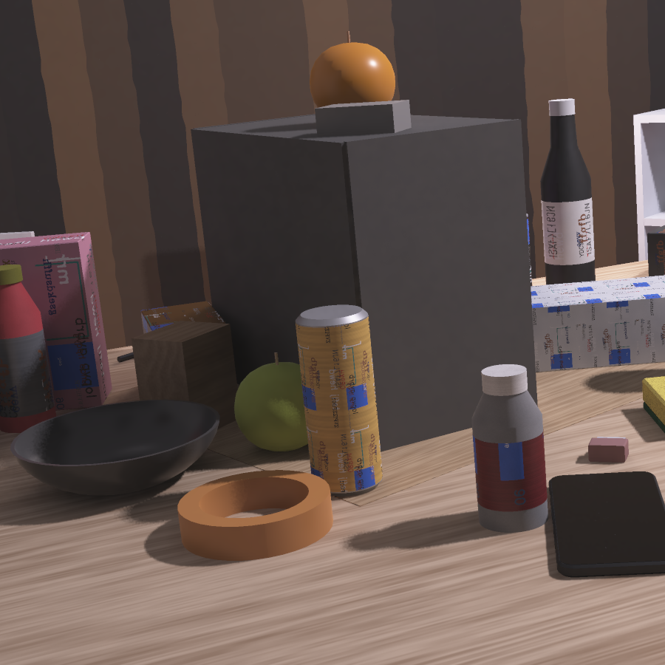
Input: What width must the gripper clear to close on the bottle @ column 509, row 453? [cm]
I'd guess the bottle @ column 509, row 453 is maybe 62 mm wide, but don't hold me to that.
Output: 4.7
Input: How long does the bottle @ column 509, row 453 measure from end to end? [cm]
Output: 11.2
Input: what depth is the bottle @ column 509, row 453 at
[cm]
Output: 82.8
